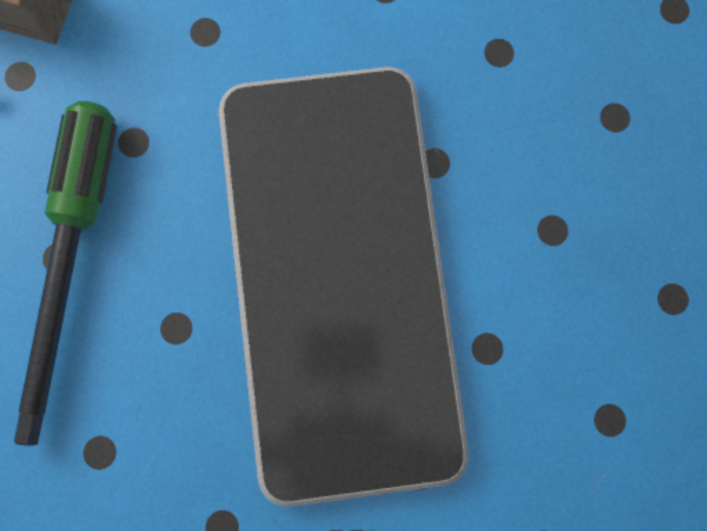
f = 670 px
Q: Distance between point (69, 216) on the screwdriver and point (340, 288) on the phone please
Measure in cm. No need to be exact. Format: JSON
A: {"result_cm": 9}
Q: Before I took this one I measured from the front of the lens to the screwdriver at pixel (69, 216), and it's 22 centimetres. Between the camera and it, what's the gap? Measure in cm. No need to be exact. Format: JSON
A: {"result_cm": 22}
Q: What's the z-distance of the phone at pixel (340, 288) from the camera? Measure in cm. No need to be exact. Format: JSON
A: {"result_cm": 23}
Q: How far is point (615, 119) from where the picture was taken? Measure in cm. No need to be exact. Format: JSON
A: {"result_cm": 24}
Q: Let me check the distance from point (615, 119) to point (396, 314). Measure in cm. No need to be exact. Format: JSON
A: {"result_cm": 11}
